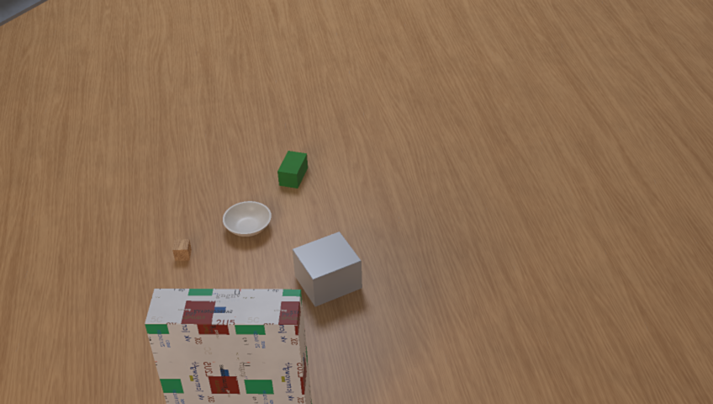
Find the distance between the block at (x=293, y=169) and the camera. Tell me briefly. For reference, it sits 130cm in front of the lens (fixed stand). The block at (x=293, y=169) sits 130cm from the camera.
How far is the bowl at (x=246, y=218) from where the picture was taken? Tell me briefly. In camera coordinates, the bowl at (x=246, y=218) has a depth of 126cm.
